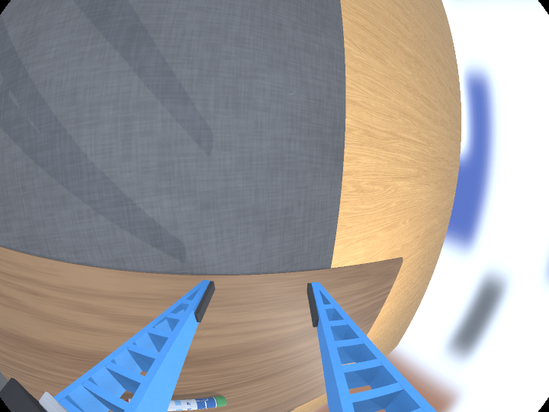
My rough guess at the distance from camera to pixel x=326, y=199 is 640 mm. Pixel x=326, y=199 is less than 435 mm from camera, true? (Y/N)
Y
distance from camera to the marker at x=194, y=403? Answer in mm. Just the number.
118
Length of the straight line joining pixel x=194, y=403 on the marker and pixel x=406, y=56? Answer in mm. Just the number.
2300
